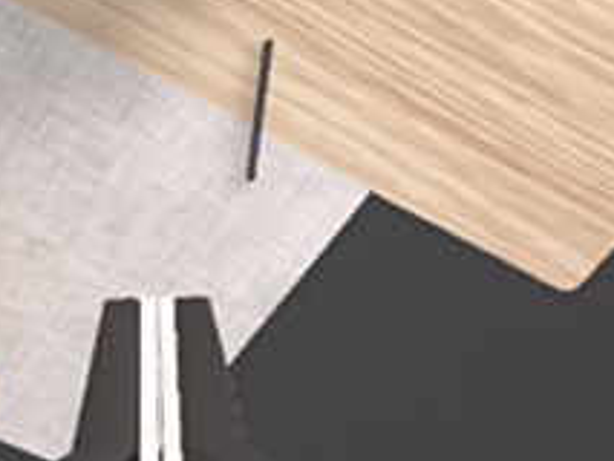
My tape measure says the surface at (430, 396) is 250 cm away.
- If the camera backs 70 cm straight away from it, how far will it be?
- 320 cm.
